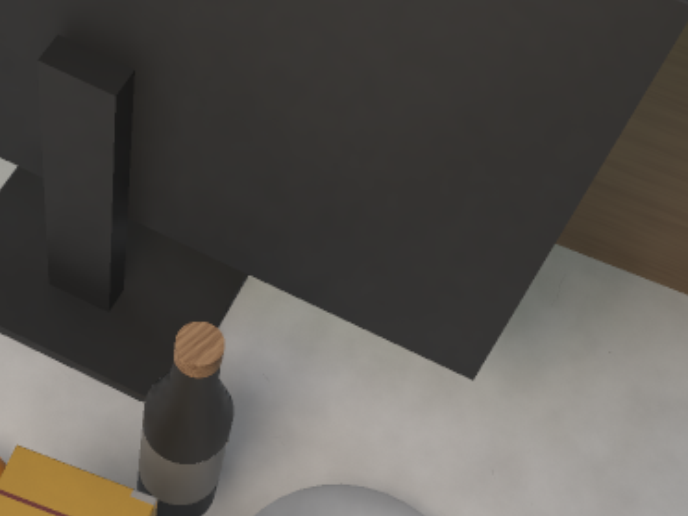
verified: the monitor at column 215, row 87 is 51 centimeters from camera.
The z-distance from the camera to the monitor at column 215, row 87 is 51 centimeters.
